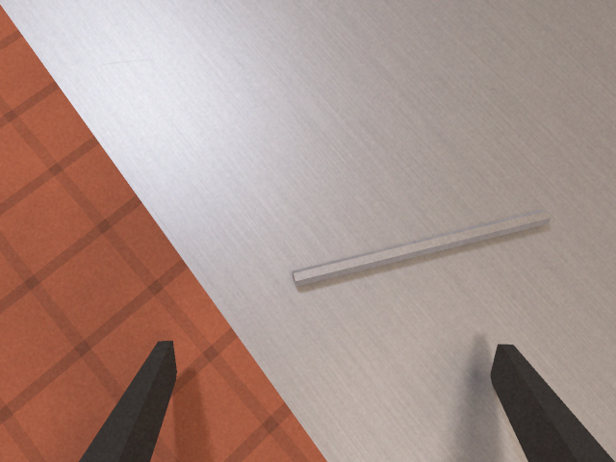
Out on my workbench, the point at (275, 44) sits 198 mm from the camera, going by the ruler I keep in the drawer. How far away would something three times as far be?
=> It works out to 594 mm.
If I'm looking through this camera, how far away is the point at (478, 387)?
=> The camera is 160 mm from the point at (478, 387).
